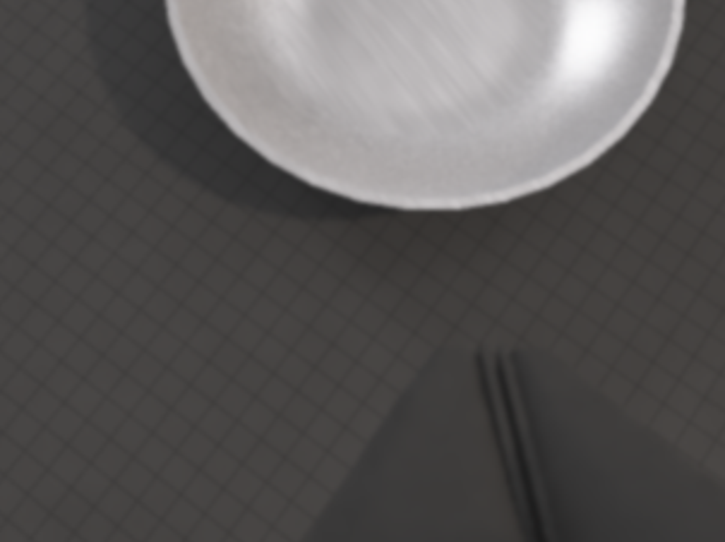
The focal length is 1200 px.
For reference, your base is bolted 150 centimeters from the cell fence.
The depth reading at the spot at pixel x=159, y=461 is 35 centimeters.
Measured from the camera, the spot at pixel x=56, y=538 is 34.3 centimeters away.
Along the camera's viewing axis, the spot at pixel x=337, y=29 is 38.7 centimeters out.
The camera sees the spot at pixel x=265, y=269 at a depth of 36.8 centimeters.
